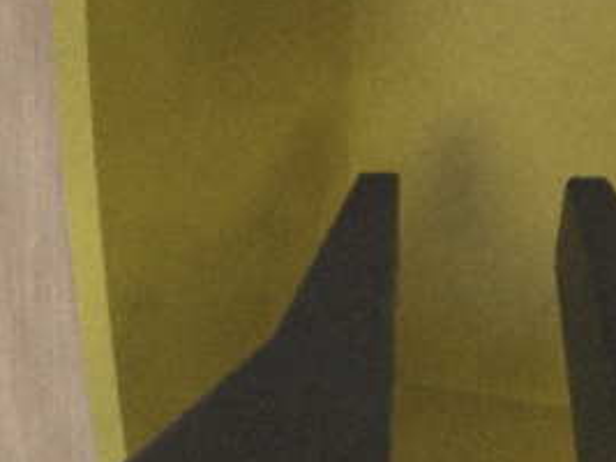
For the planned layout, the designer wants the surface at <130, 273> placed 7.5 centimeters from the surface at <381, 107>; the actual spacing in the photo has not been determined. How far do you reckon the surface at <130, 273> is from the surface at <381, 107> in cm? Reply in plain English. As the crow flies, the surface at <130, 273> to the surface at <381, 107> is 7.9 centimeters.
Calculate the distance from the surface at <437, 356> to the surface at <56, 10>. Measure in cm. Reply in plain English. In the real scene, the surface at <437, 356> and the surface at <56, 10> are separated by 11.9 centimeters, point to point.
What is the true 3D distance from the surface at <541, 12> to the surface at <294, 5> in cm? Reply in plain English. The straight-line distance between the surface at <541, 12> and the surface at <294, 5> is 4.5 centimeters.
